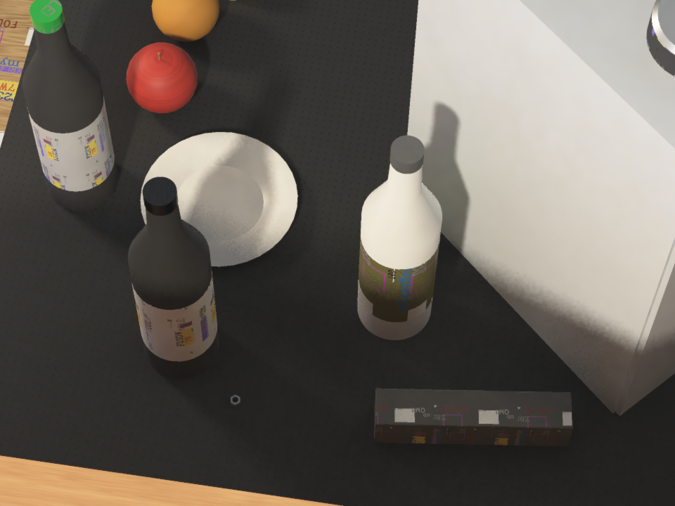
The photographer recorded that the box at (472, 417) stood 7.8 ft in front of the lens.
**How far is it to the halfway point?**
Going by the figure you gave, it's 3.9 ft.

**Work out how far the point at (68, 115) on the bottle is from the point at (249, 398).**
Straight line: 1.5 ft.

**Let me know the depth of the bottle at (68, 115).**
7.8 ft from the camera.

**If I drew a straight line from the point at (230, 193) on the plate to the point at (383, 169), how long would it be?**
0.7 ft

